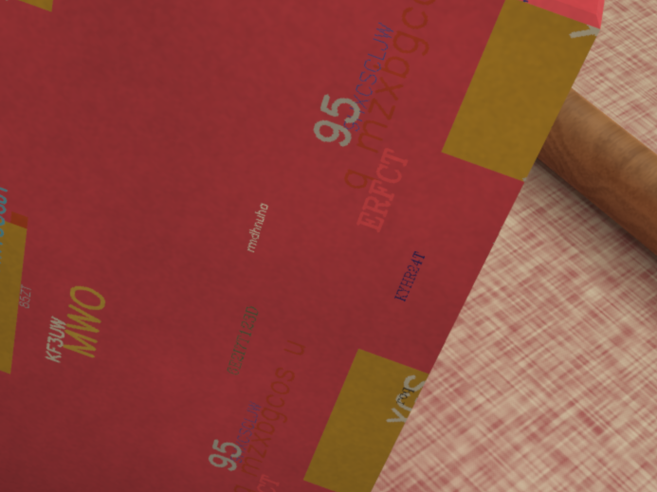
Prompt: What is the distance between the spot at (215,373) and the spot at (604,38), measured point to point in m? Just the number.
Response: 0.374

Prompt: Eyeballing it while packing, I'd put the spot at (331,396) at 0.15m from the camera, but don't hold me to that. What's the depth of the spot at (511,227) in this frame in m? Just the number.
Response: 0.405

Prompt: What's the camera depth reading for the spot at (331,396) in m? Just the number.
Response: 0.158

